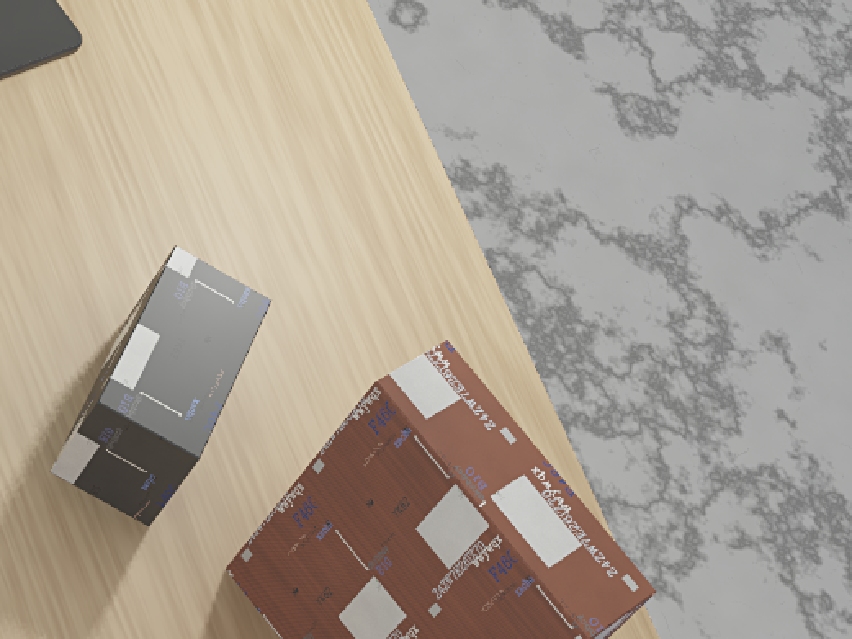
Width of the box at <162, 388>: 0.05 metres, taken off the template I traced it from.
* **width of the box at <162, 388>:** 0.05 metres
